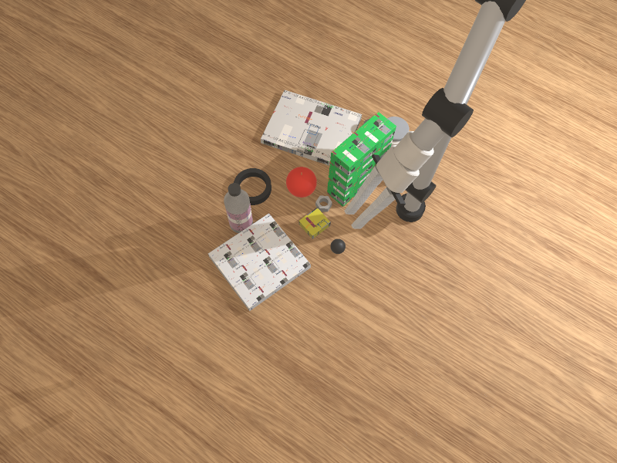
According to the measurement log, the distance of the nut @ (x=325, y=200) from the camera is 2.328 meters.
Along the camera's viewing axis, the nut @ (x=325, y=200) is 2.328 meters out.
